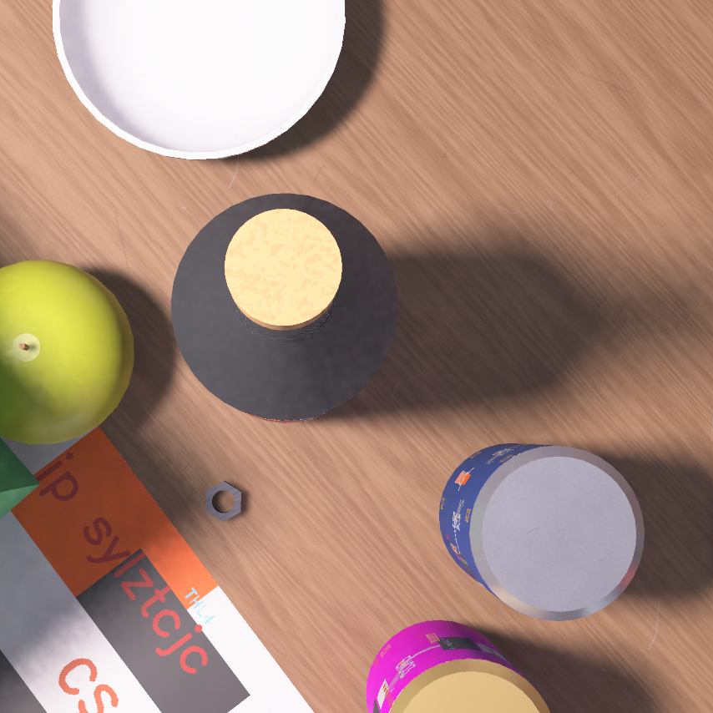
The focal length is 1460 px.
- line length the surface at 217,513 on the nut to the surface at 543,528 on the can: 6.7 in
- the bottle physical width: 2.9 in
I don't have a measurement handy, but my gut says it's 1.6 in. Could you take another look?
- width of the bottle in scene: 2.9 in
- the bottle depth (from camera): 14.7 in
